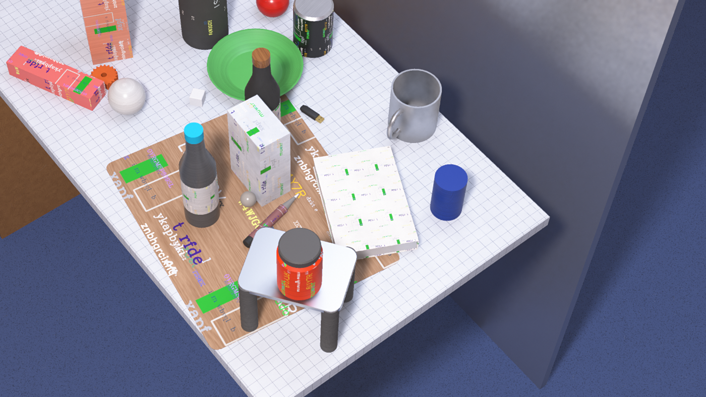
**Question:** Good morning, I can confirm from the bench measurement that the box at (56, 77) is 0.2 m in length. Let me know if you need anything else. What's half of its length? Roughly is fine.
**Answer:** That comes to 0.1 m.

